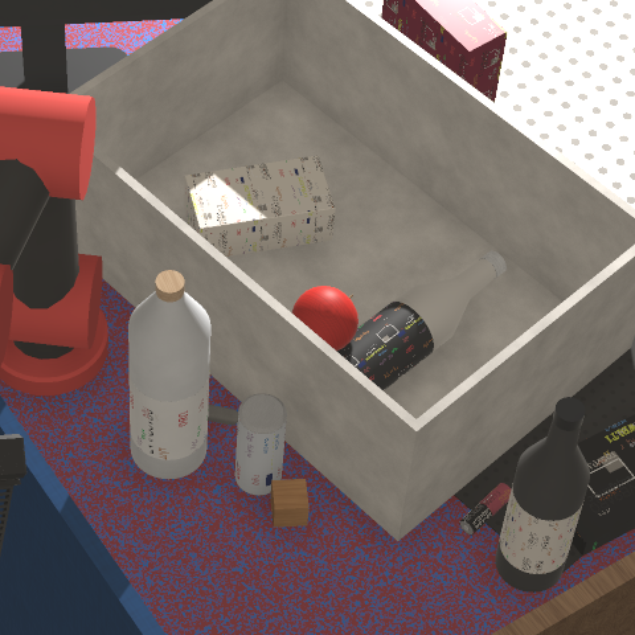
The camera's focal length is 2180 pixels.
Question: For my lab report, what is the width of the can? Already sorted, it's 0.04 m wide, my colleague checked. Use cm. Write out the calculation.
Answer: True size: about 4.0 cm, as given
No estimate is needed, so the answer is 4.0 cm.
